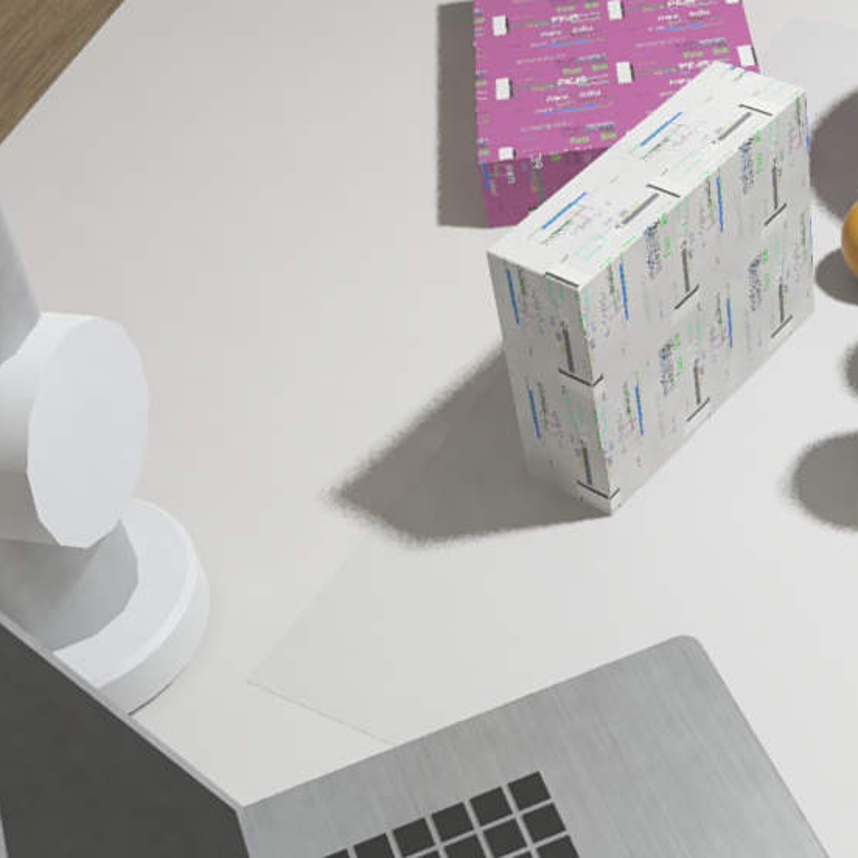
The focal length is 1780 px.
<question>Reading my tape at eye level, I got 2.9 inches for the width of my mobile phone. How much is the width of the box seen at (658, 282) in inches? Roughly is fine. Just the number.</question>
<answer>9</answer>
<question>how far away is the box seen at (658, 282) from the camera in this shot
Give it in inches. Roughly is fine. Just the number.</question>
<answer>36</answer>
